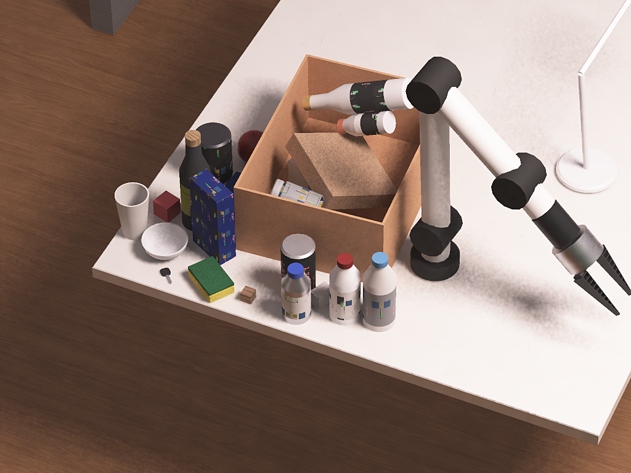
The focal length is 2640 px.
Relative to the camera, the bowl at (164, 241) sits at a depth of 5.1 metres.
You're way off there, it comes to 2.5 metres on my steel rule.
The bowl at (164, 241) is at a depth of 2.5 metres.
